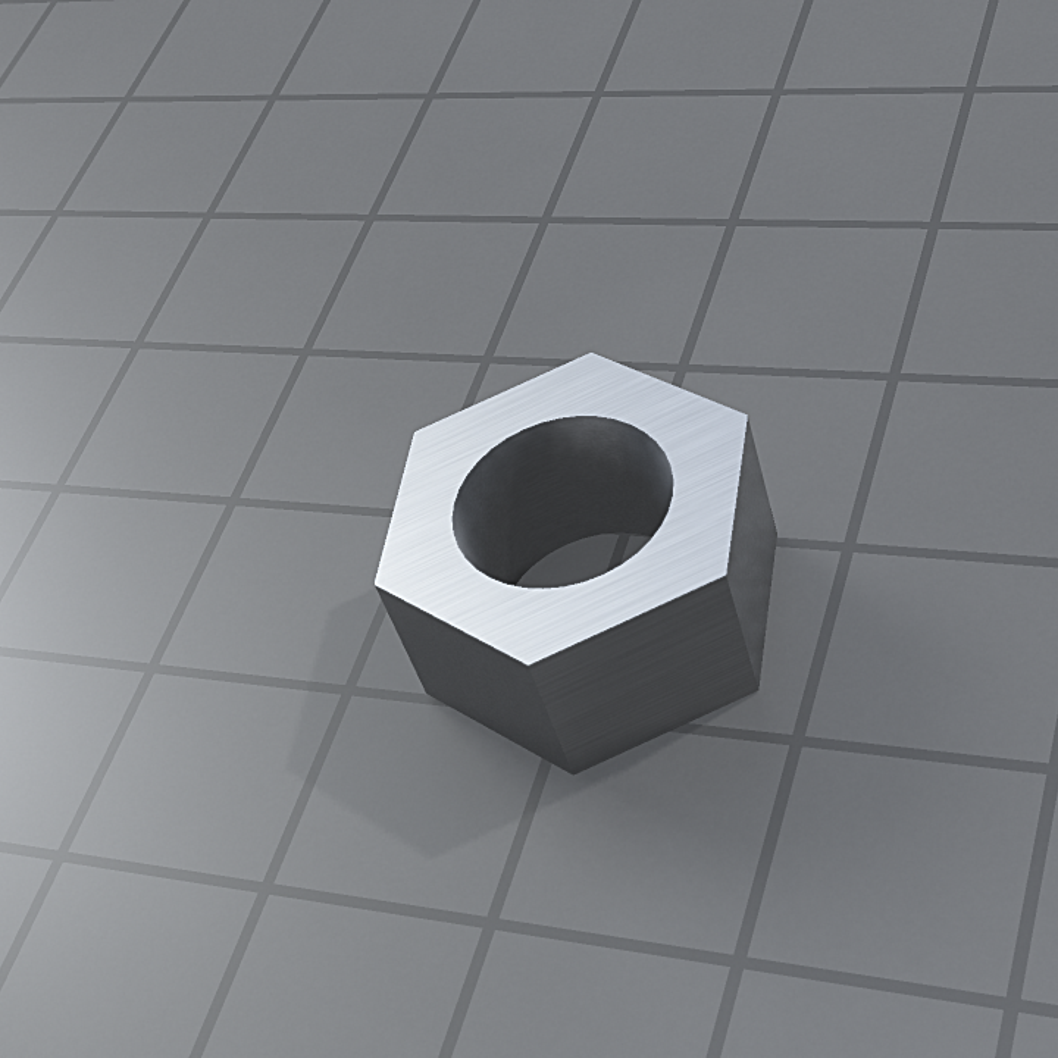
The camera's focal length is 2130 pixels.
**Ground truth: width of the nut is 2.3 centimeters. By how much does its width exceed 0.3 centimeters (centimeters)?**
That would be 2 centimeters.

